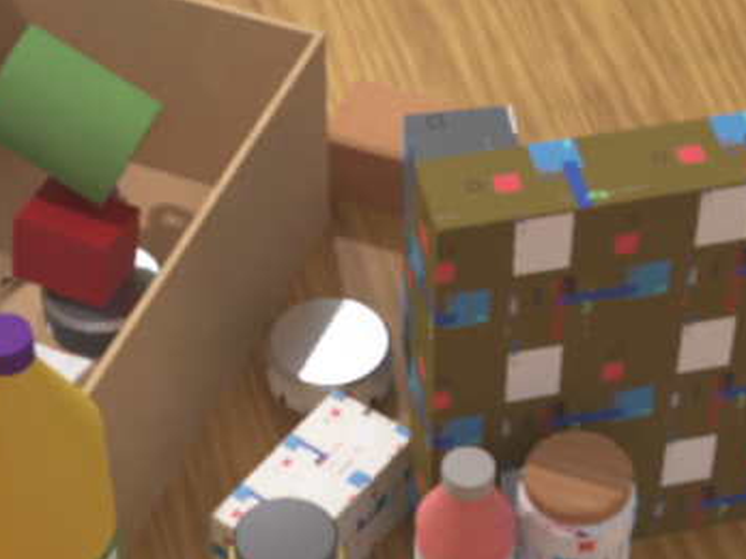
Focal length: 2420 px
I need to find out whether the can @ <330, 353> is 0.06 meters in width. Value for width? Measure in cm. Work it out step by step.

Depth ≈ 160.5 cm
Opposite edges: (267, 356), (392, 356)
Apparent size = 392 − 267 = 125 px
Real size = depth × apparent size / focal length = 160.5 × 125 / 2420 = 8.3 cm
